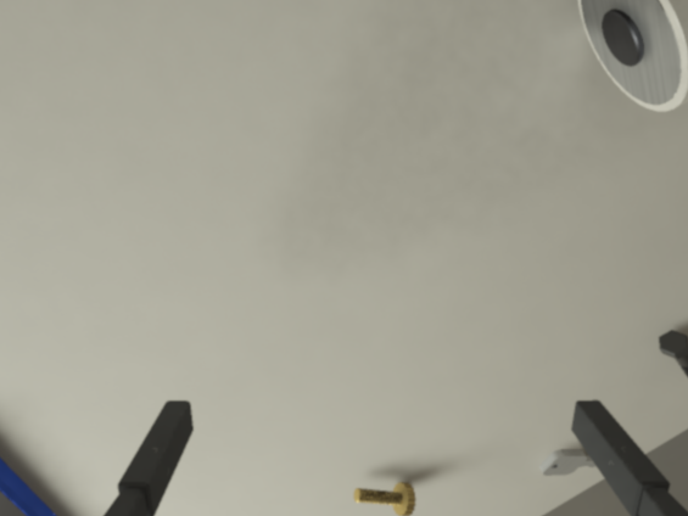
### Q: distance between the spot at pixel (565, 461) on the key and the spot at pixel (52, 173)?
25 cm

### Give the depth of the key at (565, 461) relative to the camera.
23.5 cm

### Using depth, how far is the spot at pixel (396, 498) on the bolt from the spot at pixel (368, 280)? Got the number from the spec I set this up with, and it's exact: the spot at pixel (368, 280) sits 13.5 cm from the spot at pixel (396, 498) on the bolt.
13.5 cm

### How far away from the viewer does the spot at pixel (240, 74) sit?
9.8 cm

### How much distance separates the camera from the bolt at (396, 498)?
22.3 cm

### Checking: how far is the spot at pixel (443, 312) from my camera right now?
15.6 cm

